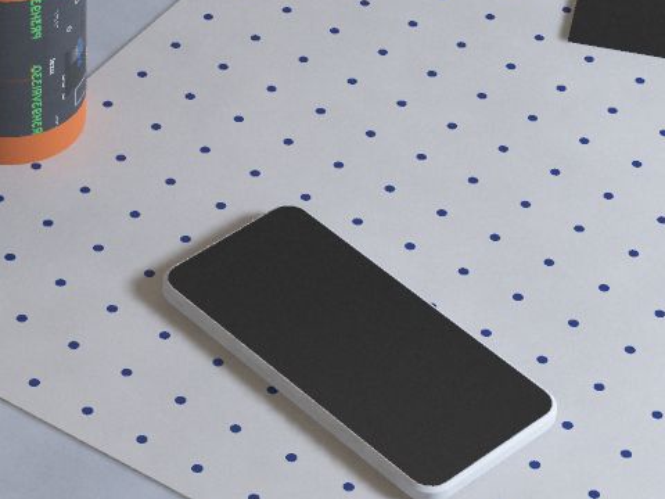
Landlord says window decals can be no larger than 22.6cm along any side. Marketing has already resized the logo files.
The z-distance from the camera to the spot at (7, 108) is 113.4cm.
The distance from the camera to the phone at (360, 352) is 107.4cm.
